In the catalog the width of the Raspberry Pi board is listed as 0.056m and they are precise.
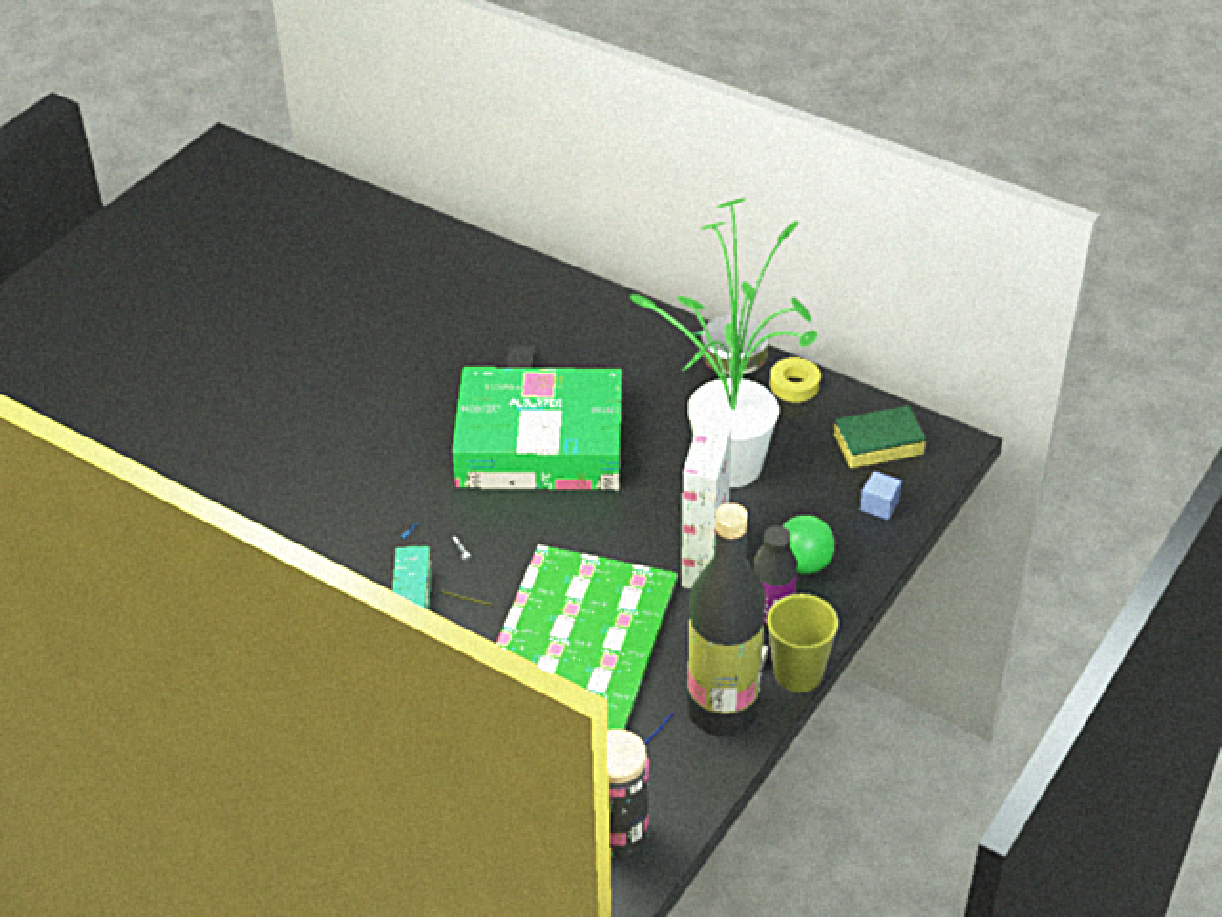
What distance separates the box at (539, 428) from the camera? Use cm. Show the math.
True size ≈ 19.4 cm
Opposite edges: (457, 428), (619, 428)
Size in pixels = 619 - 457 = 162 px
Focal length ≈ 1980 px
Distance = focal length × true size / size in pixels = 1980 × 19.4 / 162 = 237.1 cm
